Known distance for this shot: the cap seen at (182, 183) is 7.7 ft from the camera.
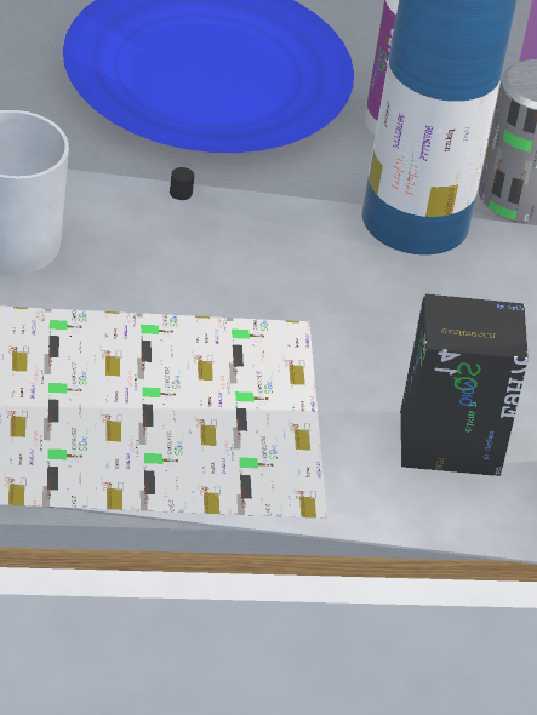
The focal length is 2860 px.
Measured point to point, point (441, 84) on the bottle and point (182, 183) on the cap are 0.8 ft apart.
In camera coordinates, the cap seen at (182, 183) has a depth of 7.7 ft.
